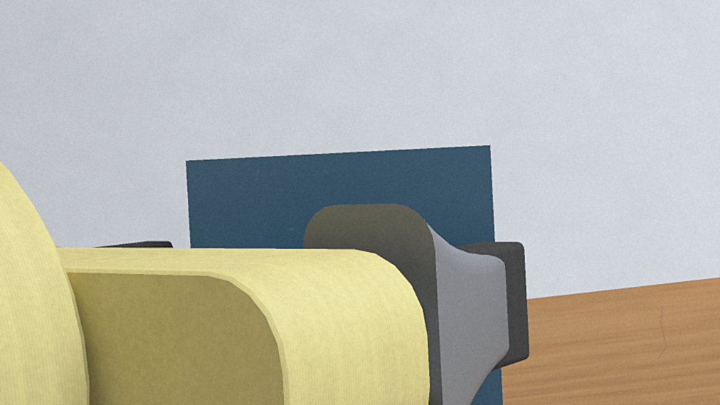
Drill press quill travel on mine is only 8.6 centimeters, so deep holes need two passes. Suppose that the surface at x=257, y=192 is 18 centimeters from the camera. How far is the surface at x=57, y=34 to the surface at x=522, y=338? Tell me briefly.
89 centimeters
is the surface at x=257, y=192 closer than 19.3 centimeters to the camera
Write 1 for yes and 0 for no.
1
